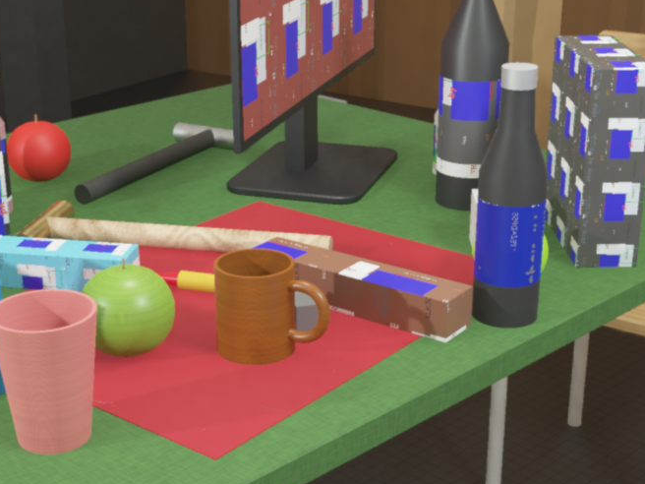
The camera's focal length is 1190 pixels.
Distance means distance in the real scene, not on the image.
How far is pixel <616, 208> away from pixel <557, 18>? 161 centimeters.
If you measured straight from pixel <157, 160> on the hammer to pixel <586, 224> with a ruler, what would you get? 56.8 centimeters.
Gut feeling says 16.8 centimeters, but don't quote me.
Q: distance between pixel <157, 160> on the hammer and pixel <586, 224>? 56.8 centimeters.
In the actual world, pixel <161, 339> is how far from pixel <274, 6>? 45 centimeters.
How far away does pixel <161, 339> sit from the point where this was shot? 100.9 centimeters.
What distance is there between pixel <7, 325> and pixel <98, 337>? 12.2 centimeters.
